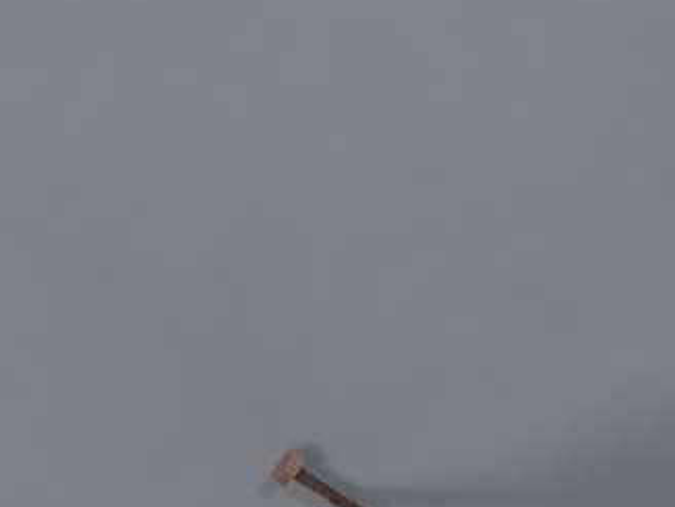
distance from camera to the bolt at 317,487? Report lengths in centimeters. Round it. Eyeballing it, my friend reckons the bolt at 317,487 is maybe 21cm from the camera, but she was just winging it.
Roughly 12cm.
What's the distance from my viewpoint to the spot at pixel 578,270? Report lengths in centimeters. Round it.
Roughly 12cm.
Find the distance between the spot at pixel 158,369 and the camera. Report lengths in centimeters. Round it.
Roughly 12cm.
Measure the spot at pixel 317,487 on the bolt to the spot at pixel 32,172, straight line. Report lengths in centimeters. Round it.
Roughly 8cm.
